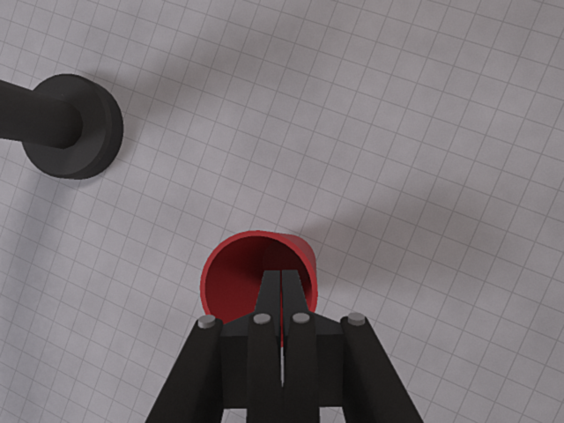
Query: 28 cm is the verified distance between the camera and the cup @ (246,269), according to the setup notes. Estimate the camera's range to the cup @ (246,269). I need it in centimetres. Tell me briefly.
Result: The depth is 28 cm.
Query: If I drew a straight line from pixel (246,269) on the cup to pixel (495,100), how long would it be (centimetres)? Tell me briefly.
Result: Straight line: 22.8 cm.
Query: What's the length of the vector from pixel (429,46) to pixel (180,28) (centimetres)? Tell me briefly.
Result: 21 cm
